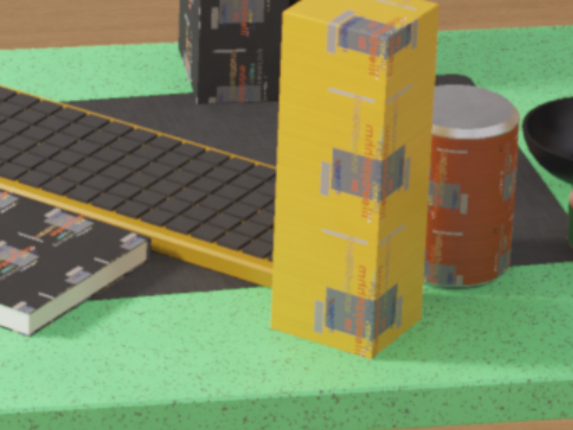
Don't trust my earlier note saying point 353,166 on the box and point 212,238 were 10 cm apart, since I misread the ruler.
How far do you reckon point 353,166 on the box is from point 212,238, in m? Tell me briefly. 0.18 m or so.
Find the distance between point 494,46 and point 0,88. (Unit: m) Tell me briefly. Roughly 0.37 m in a straight line.
